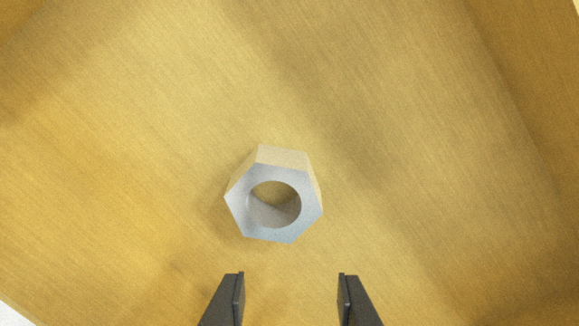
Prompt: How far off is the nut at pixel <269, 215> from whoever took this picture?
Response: 177 millimetres

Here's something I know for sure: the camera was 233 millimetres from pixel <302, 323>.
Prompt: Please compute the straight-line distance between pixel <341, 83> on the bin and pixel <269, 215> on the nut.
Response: 73 millimetres

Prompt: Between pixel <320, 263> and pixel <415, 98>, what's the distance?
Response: 105 millimetres

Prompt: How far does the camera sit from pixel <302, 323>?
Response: 233 millimetres

